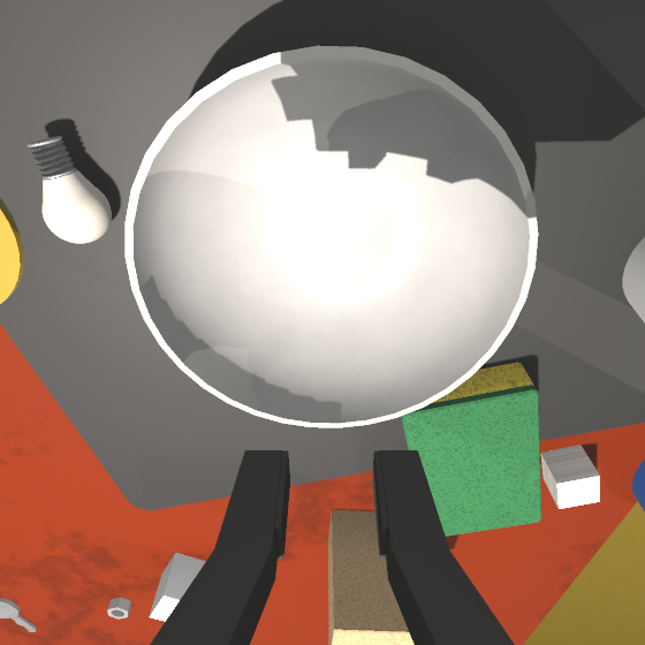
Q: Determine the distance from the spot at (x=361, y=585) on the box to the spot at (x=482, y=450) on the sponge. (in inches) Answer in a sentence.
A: The distance from the spot at (x=361, y=585) on the box to the spot at (x=482, y=450) on the sponge is 4.4 inches.
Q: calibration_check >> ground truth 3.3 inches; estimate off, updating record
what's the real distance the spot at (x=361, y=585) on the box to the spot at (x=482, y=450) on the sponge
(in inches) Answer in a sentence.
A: In the real scene, the spot at (x=361, y=585) on the box and the spot at (x=482, y=450) on the sponge are separated by 3.3 inches, point to point.
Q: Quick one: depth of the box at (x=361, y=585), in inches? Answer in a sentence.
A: The scene depth at the box at (x=361, y=585) is 8.5 inches.
